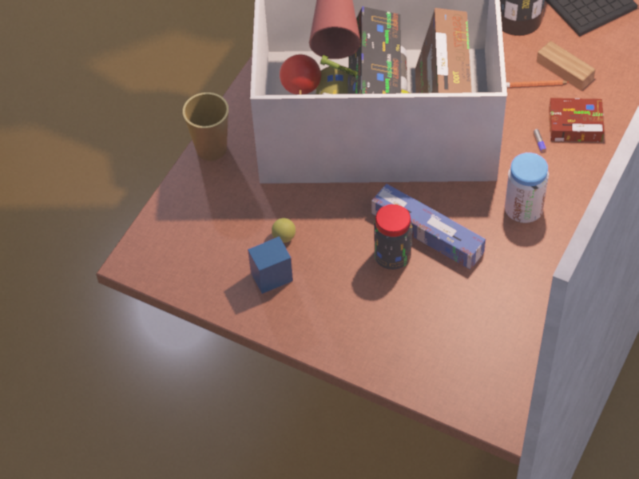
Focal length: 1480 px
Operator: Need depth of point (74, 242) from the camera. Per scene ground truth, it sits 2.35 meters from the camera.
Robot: 2.35 meters
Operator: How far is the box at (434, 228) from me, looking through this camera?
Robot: Roughly 1.71 meters
